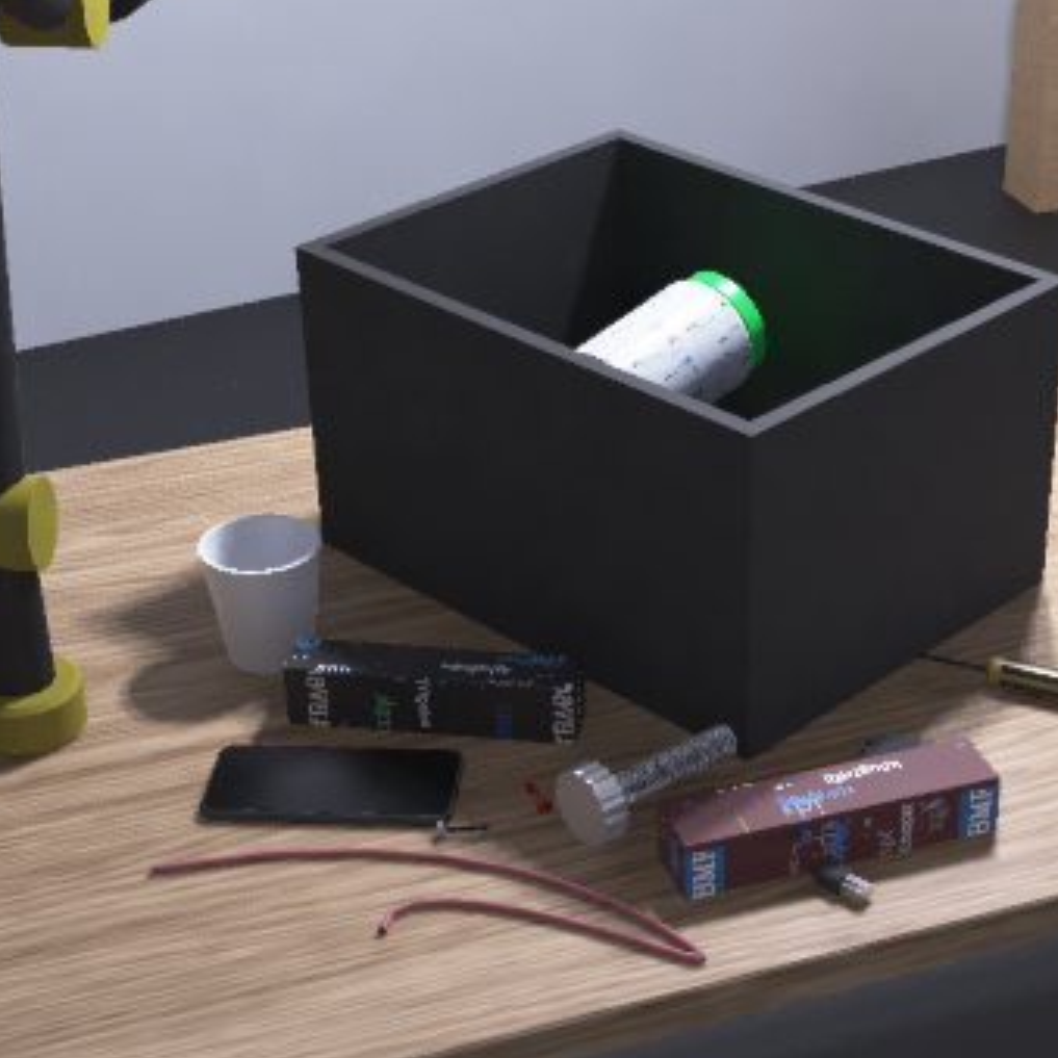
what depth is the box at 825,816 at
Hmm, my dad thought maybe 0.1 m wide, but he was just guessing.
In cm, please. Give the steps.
Actual size ~ 5.6 cm
Opposite edges: (818, 768), (839, 862)
Apparent size = sqrt((839 - 818)**2 + (862 - 768)**2) = 96 px
Focal length ~ 2510 px
Distance = focal length * actual size / apparent size = 2510 * 5.6 / 96 = 146.4 cm
